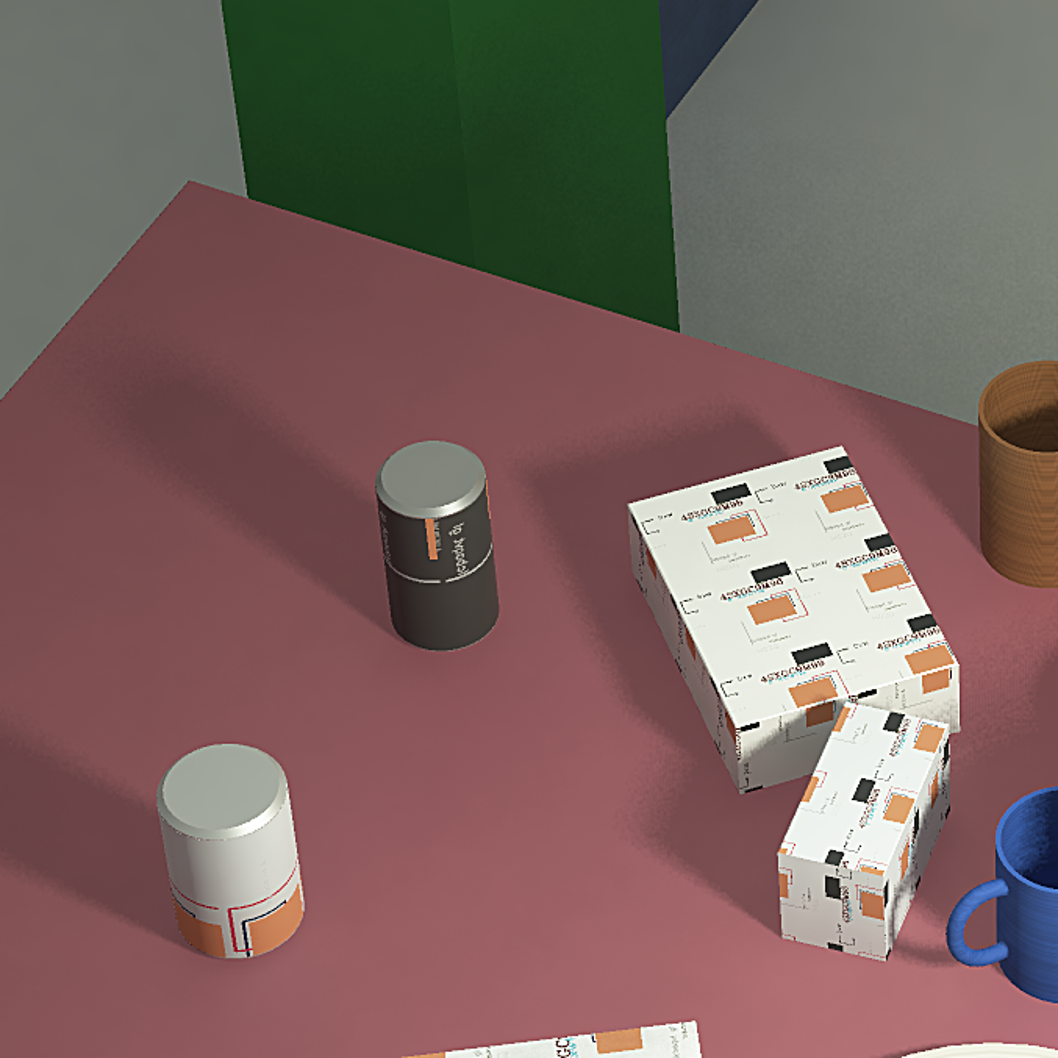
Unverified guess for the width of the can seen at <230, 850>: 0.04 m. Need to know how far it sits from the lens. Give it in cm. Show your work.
Actual size ≈ 7.2 cm
Edge pixels: (168, 861), (294, 840)
Apparent size = √((294 − 168)² + (861 − 840)²) = 128 px
Focal length ≈ 5470 px
Depth = focal length × actual size ÷ apparent size = 5470 × 7.2 ÷ 128 = 307.7 cm
